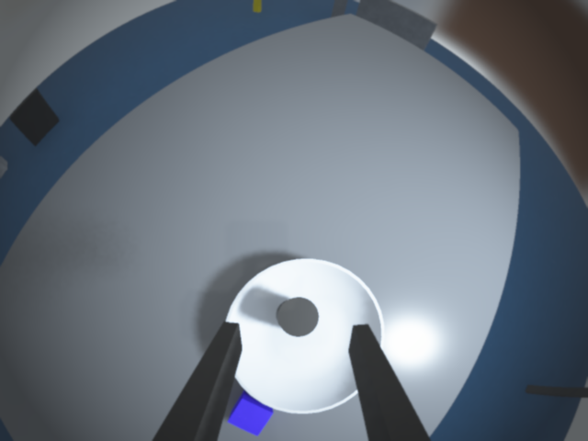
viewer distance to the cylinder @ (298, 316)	19 cm
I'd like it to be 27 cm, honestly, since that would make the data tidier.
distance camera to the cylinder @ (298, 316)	19 cm
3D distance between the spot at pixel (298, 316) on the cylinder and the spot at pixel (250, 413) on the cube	12 cm
